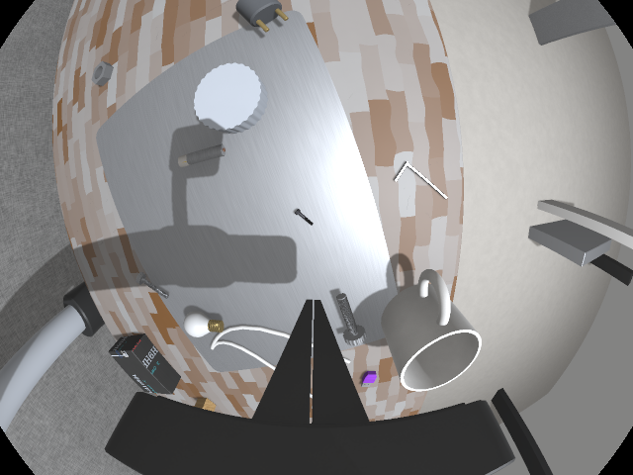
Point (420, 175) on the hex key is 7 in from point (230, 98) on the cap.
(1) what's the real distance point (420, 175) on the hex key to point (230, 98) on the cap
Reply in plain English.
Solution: The direct distance between point (420, 175) on the hex key and point (230, 98) on the cap works out to 7 in.
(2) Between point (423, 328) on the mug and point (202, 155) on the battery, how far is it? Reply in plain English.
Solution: From point (202, 155) on the battery to point (423, 328) on the mug it is 10 in.
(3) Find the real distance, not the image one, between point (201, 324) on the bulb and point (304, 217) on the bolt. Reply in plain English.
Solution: The direct distance between point (201, 324) on the bulb and point (304, 217) on the bolt works out to 7 in.
